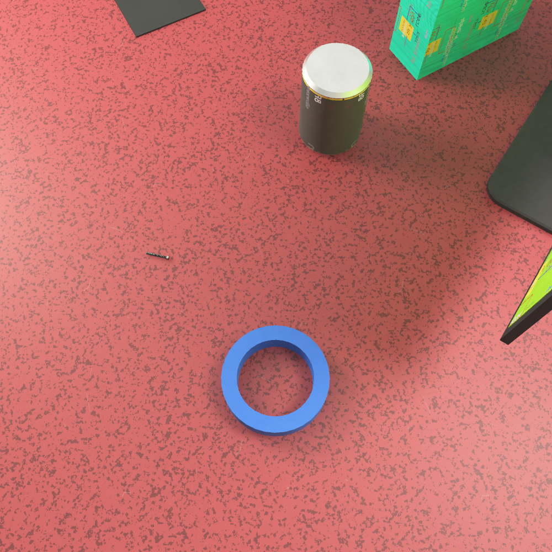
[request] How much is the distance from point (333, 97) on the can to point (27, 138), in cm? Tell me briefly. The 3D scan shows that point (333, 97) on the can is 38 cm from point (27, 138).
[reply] No need to estimate: it's 38 cm.
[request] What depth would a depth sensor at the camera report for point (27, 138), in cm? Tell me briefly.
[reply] The camera is 73.8 cm from point (27, 138).
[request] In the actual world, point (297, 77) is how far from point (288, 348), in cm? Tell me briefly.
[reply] It comes to 36 cm.
